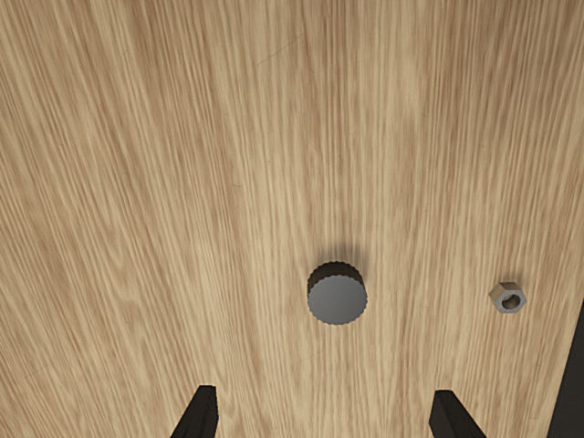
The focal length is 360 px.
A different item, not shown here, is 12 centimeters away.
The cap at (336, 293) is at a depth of 20.1 centimeters.
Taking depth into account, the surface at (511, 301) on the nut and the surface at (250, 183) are 16.8 centimeters apart.
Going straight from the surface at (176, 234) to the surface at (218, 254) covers 2.6 centimeters.
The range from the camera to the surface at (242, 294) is 22.1 centimeters.
